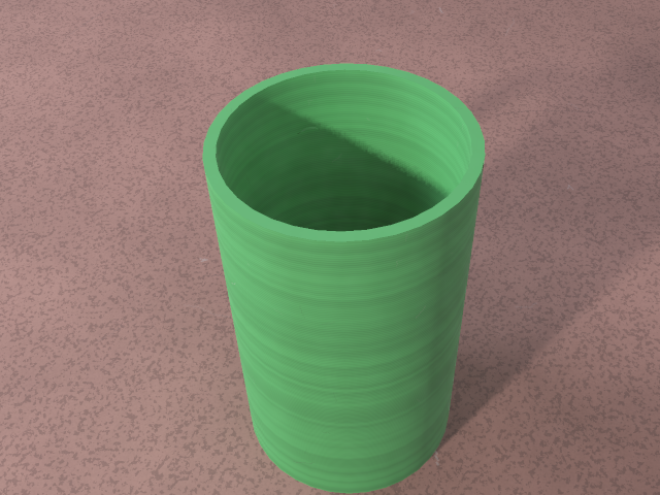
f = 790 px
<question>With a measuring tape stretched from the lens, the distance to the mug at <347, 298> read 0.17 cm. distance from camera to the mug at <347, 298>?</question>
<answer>0.17 cm can't be right. It looks like about 0.175m.</answer>
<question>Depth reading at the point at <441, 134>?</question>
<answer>Somewhere near 0.202m.</answer>
